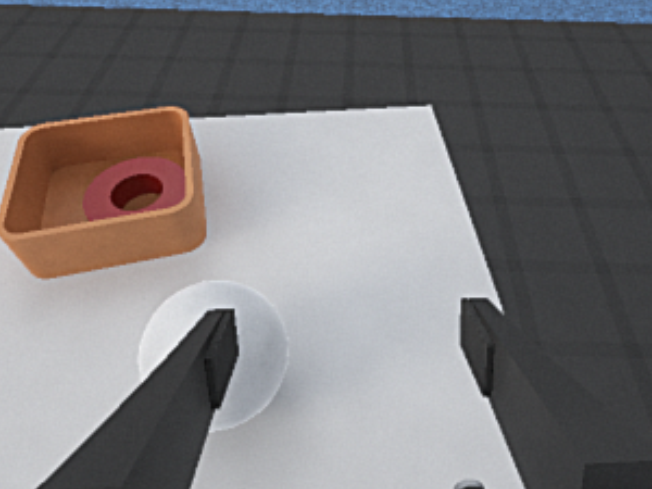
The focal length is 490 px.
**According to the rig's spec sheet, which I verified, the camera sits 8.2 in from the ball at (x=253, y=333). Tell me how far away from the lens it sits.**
8.2 in

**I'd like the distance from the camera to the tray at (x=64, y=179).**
about 13.6 in

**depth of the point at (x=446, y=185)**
about 13.3 in

